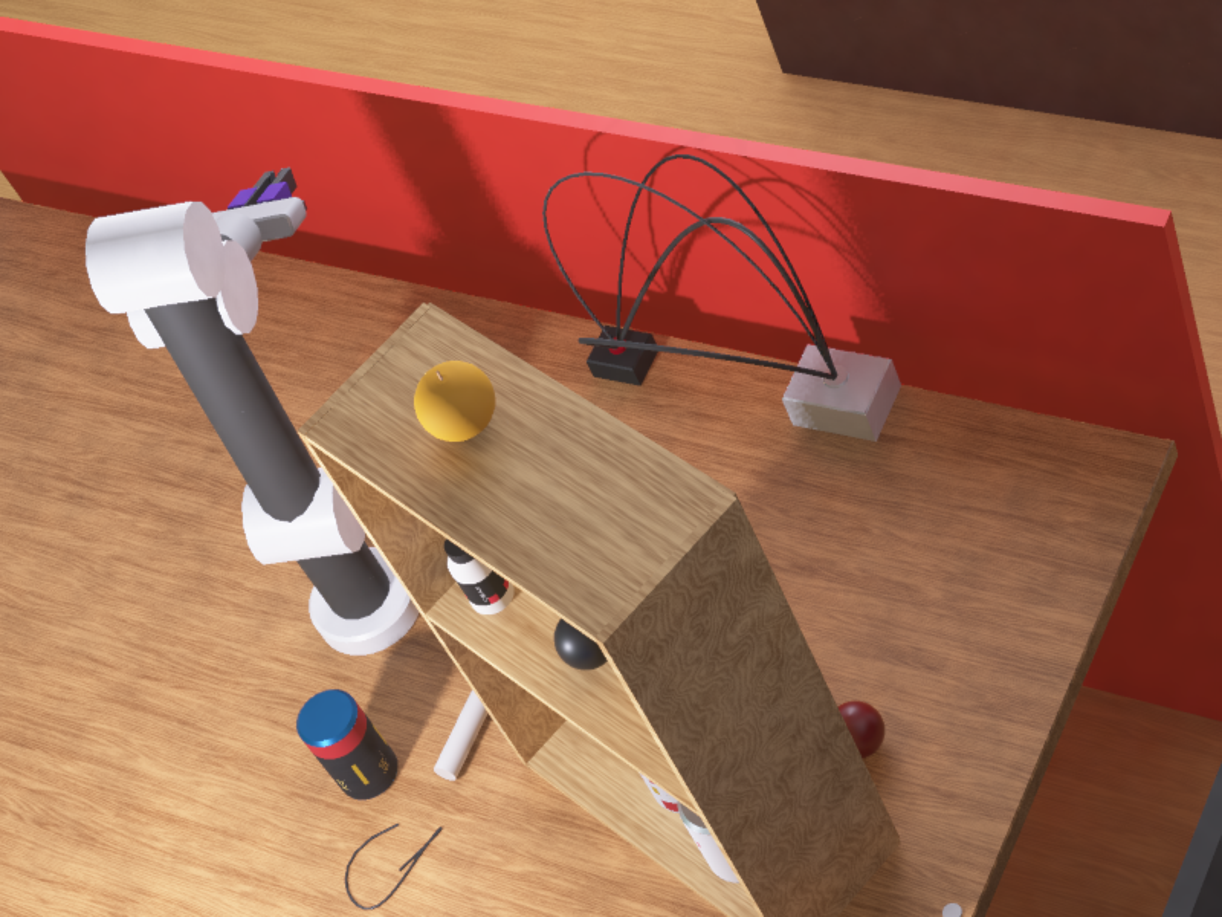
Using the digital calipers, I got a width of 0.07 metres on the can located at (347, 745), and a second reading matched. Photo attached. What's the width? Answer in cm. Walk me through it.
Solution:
Physical size ≈ 7.0 cm (your figure)
Answer: 7.0 cm
